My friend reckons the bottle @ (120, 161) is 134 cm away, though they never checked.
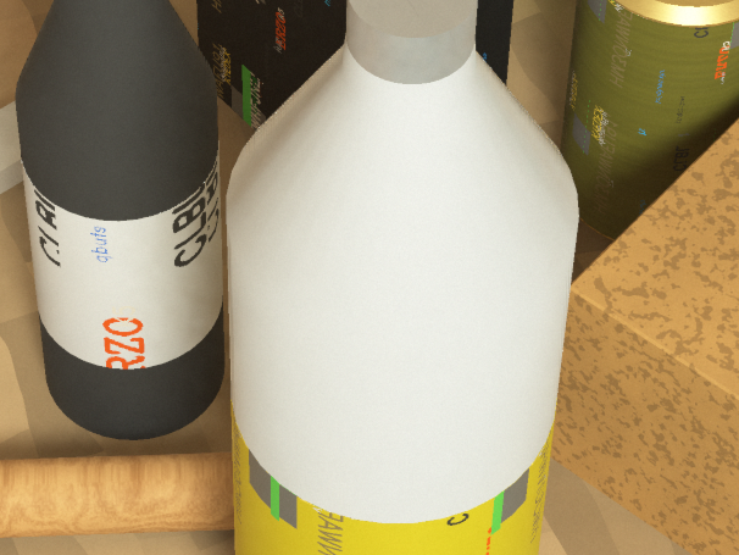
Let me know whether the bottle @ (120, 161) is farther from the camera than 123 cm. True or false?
false
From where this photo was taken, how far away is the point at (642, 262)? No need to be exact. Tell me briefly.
The point at (642, 262) sits 92 cm from the camera.
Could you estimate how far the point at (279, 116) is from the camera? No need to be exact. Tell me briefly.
The distance from the camera to the point at (279, 116) is 74 cm.
